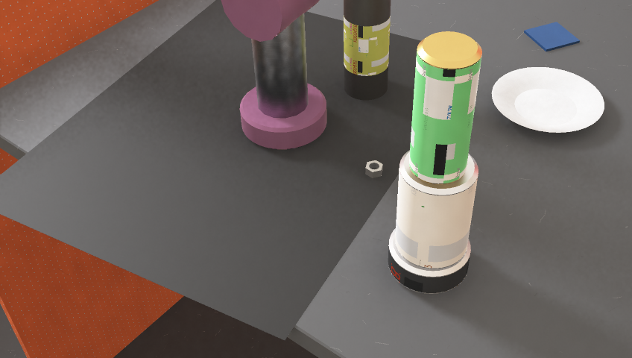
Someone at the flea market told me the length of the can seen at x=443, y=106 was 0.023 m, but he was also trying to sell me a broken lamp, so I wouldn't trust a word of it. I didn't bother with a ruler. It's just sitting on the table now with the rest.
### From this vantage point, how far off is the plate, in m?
1.022 m

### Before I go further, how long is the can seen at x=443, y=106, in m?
0.138 m

